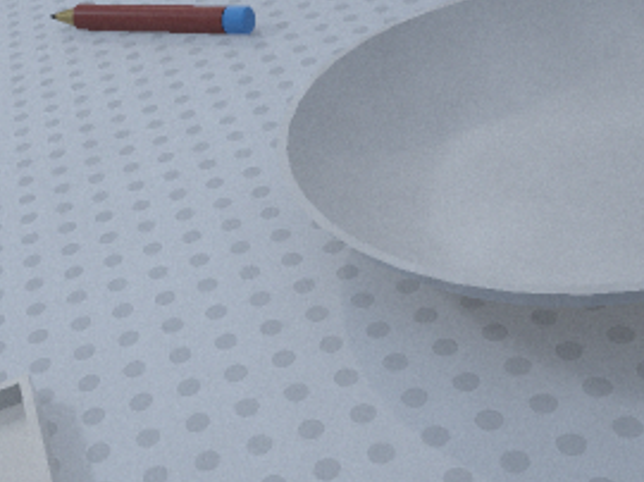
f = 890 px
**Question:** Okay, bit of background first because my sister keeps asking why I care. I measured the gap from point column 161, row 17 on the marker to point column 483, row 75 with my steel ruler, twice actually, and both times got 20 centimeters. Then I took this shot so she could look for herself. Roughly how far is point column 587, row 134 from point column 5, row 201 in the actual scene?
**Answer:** 25 centimeters

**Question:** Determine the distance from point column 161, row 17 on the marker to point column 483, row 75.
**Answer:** 20 centimeters

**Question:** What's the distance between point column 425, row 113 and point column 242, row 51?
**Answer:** 14 centimeters

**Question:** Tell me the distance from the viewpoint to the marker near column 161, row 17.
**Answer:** 50 centimeters

